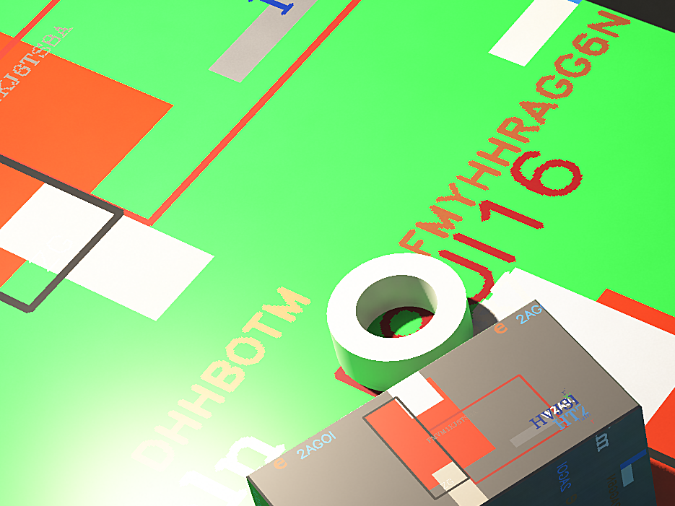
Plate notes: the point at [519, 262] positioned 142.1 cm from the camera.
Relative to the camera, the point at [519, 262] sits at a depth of 142.1 cm.
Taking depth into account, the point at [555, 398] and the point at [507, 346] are 3.8 cm apart.
